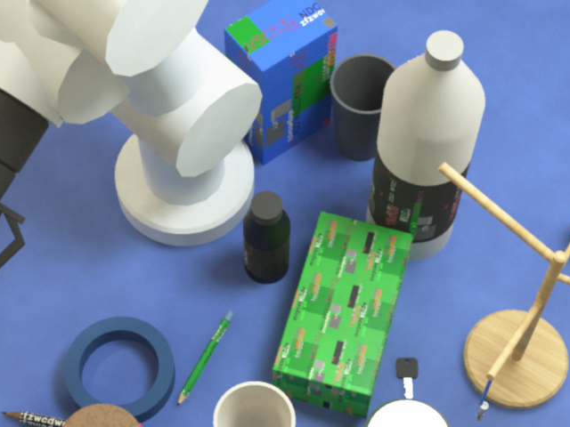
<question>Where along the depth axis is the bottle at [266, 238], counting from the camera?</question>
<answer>Looks like 124.9 cm.</answer>
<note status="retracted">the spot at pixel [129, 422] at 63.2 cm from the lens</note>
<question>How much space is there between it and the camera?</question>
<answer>That's 113.4 cm.</answer>
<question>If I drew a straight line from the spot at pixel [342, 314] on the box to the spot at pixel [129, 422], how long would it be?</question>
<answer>The distance is about 23.4 cm.</answer>
